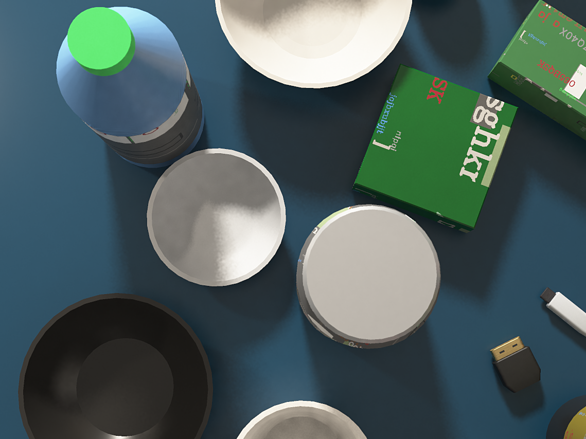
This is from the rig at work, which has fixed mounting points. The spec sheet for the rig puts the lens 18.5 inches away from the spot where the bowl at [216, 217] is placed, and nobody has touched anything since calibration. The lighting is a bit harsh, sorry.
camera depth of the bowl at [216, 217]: 18.5 inches
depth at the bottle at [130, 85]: 14.4 inches
